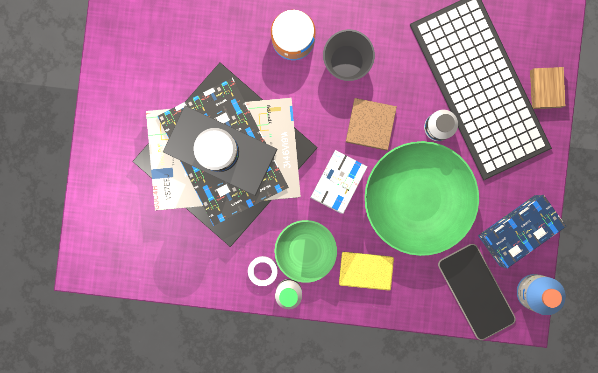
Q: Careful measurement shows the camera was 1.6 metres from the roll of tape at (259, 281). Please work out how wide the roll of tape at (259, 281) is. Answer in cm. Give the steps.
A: Distance from the camera ≈ 160.0 cm (as stated)
Endpoints: (248, 271), (277, 271)
Apparent size = 277 − 248 = 29 px
Focal length ≈ 1240 px
True size = distance from the camera × apparent size / focal length = 160.0 × 29 / 1240 = 3.7 cm
